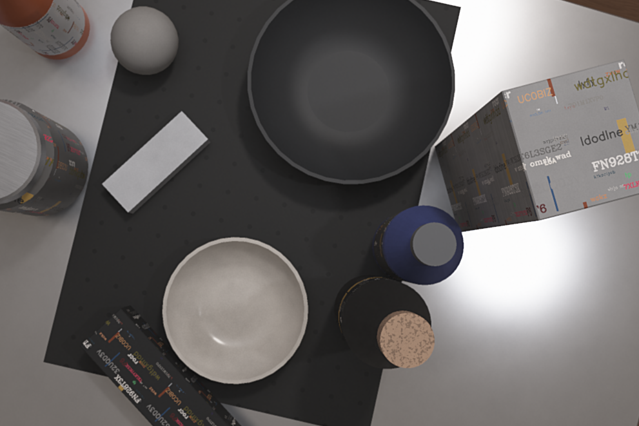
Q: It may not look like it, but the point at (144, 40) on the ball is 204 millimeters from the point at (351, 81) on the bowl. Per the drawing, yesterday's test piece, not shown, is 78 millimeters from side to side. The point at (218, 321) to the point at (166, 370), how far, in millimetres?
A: Straight line: 70 millimeters.
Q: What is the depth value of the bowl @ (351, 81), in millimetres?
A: The depth is 714 millimeters.
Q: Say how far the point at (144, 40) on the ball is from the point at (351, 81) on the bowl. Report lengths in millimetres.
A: 204 millimeters, as you mentioned.
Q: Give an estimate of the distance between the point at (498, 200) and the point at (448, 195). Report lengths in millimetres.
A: 163 millimeters
